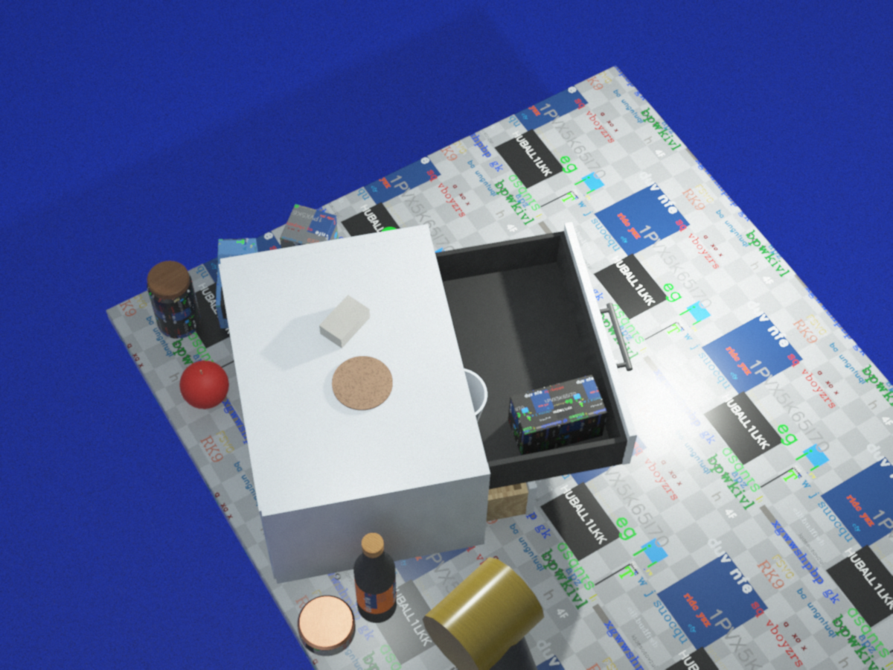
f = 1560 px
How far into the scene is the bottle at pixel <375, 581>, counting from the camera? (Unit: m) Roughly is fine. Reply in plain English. Around 2.2 meters.
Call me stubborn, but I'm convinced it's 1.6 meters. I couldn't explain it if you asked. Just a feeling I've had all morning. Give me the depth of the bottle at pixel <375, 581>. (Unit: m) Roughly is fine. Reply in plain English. Maybe 2.2 meters.
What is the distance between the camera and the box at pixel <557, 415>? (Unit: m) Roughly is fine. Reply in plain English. That's 2.3 meters.
